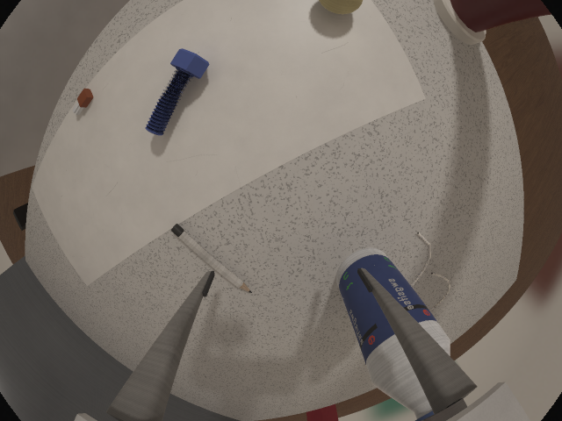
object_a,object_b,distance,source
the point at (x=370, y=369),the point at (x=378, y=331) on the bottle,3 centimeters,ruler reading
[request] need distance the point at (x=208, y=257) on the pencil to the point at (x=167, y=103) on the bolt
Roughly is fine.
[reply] About 15 centimeters.
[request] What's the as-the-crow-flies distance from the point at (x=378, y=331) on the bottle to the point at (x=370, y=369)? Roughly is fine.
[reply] 3 centimeters.
